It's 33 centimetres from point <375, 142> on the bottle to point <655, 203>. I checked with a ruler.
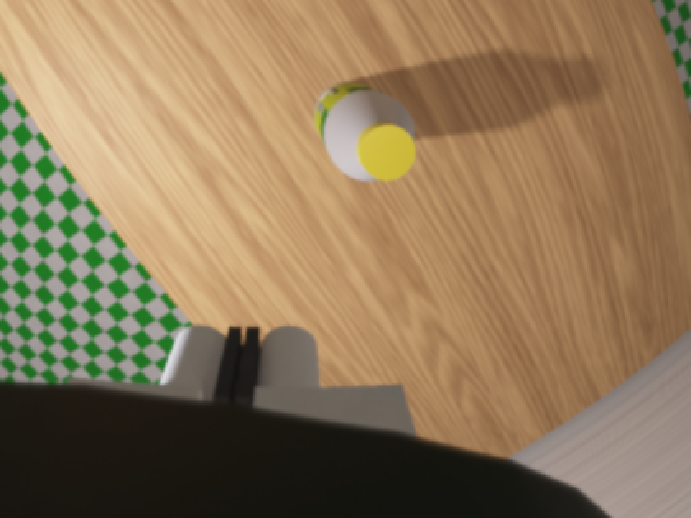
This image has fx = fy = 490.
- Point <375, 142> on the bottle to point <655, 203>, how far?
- 33 centimetres, as you mentioned.
